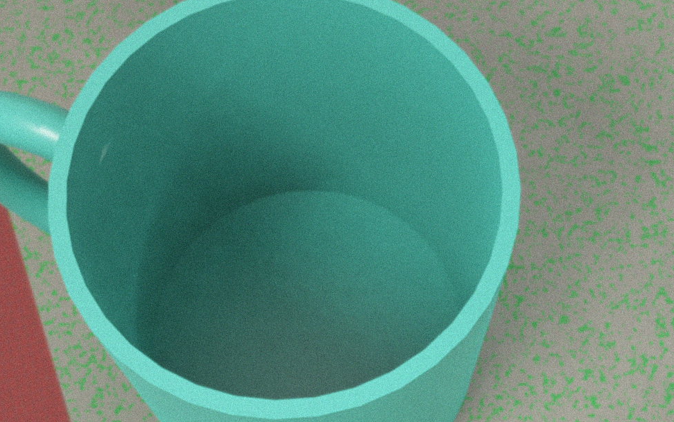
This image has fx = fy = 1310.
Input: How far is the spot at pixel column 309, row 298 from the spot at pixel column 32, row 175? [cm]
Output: 7.1
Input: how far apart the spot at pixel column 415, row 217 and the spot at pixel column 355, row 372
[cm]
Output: 3.9
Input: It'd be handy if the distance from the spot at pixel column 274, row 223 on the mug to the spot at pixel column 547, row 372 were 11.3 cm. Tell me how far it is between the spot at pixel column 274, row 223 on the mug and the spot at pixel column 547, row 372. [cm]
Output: 7.5
